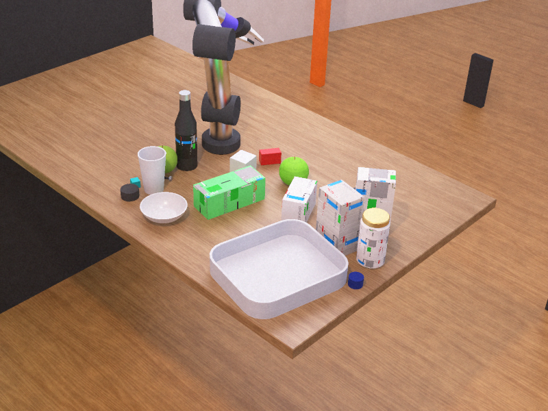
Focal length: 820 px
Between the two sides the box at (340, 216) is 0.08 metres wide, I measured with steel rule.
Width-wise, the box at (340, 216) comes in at 0.08 metres.
